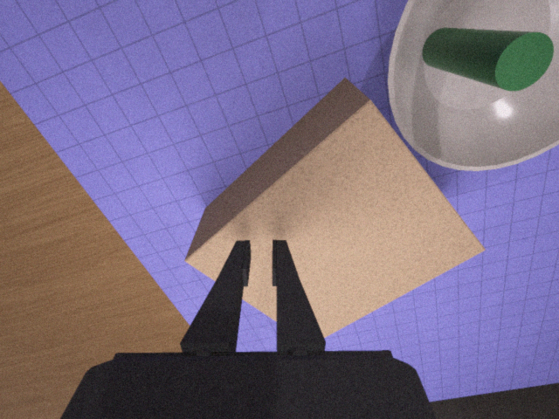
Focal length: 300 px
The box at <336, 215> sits 17 centimetres from the camera.
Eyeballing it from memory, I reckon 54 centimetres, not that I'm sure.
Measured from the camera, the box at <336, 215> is 17 centimetres away.
